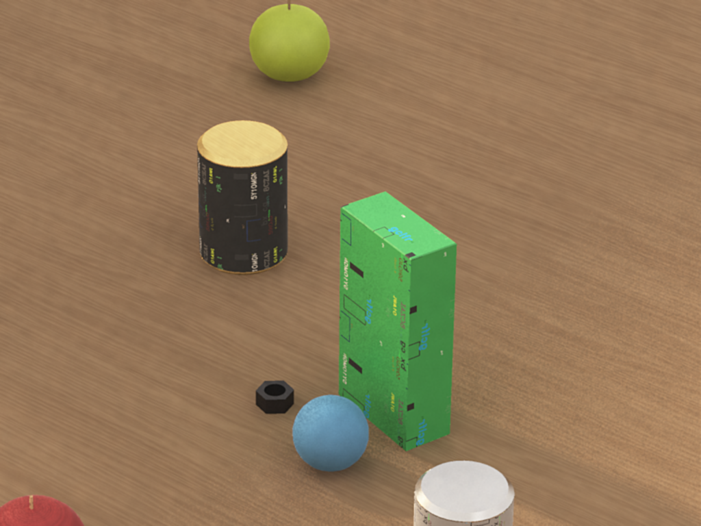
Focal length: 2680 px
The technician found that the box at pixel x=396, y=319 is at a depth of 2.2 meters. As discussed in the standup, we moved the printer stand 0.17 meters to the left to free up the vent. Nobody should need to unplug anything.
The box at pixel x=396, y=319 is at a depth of 2.2 meters.
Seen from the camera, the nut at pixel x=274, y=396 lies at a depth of 2.3 meters.
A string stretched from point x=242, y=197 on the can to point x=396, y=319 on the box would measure 0.3 meters.
